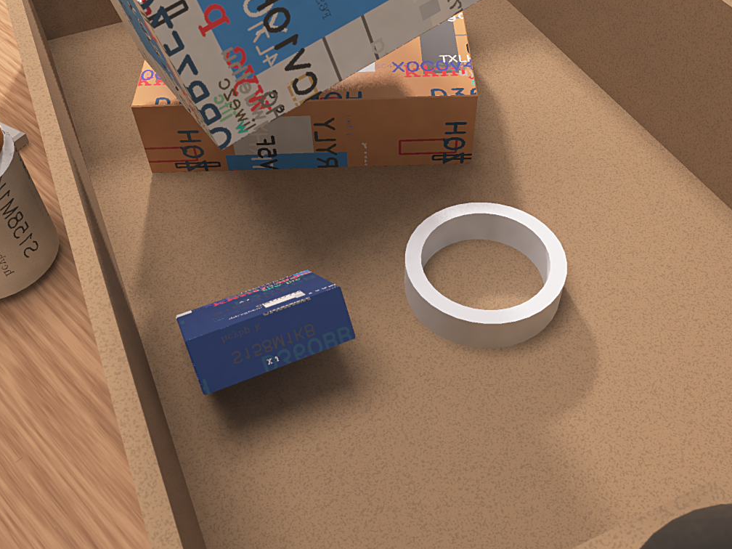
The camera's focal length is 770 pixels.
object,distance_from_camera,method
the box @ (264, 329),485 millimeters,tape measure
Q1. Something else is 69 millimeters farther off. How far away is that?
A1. 554 millimeters

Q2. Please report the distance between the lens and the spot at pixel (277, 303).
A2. Approx. 500 millimeters

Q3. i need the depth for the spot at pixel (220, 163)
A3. Approx. 689 millimeters

